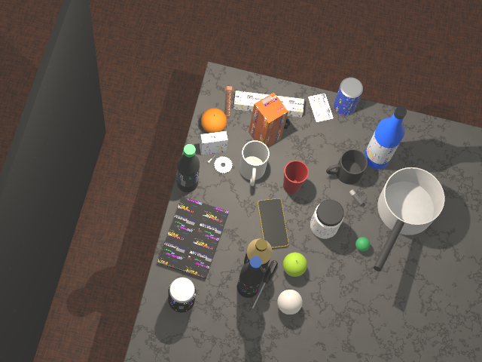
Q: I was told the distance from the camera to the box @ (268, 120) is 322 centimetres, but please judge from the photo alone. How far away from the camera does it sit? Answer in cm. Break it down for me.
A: Real size ≈ 9.0 cm
Edge pixels: (252, 114), (284, 123)
Apparent size = √((284 − 252)² + (123 − 114)²) = 33 px
Focal length ≈ 940 px
Depth = focal length × real size / apparent size = 940 × 9.0 / 33 = 256.4 cm
